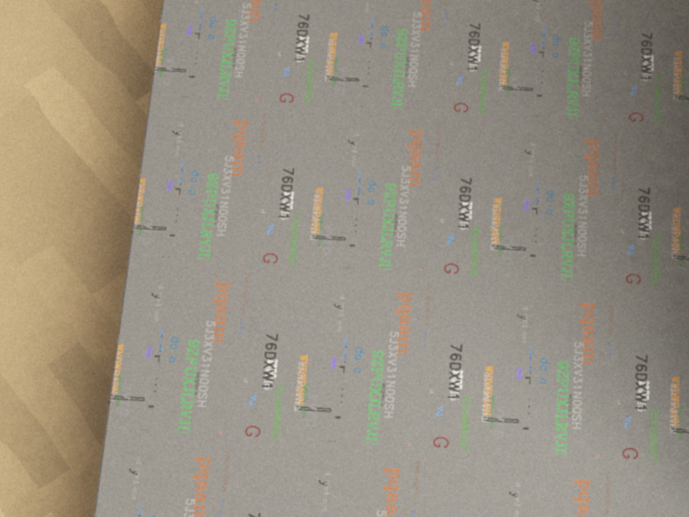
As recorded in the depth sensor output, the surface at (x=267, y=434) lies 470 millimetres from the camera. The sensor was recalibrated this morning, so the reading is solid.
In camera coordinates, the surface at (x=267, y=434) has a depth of 470 millimetres.
